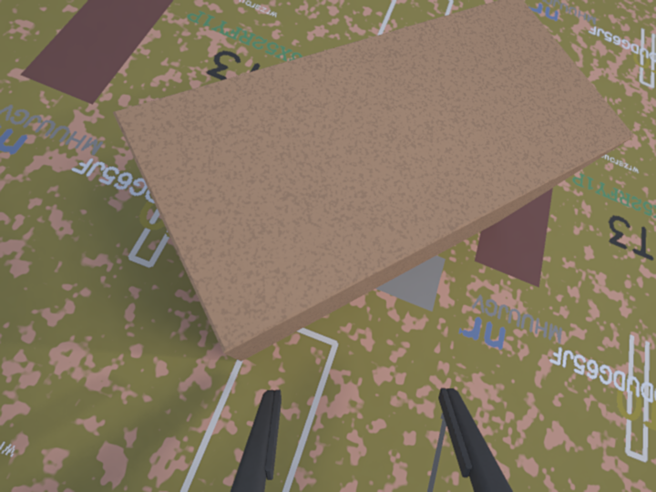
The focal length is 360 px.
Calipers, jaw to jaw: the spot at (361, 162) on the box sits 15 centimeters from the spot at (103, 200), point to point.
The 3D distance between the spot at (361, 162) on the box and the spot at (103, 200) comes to 15 centimeters.
